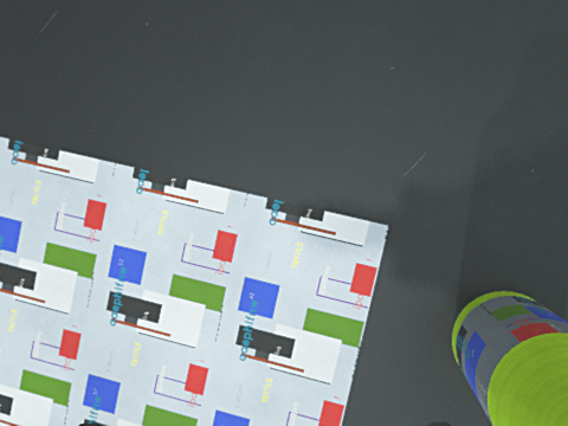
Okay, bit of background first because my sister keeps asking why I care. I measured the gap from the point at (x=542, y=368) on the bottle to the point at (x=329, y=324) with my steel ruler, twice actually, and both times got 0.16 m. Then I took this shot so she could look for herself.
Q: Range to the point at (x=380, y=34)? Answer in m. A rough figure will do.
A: 0.37
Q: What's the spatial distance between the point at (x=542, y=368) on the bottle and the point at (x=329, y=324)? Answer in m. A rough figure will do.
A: 0.16
